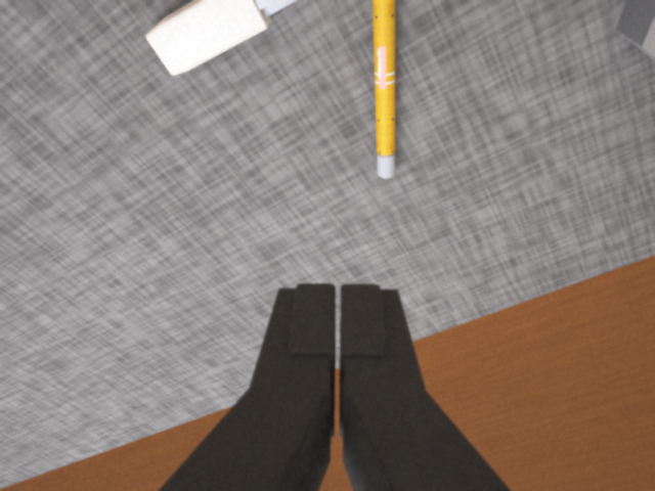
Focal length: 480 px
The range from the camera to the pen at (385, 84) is 0.185 metres.
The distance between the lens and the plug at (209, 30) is 0.168 metres.
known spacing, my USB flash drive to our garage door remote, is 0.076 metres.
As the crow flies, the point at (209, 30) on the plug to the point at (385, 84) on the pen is 0.067 metres.
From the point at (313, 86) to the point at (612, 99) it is 0.121 metres.
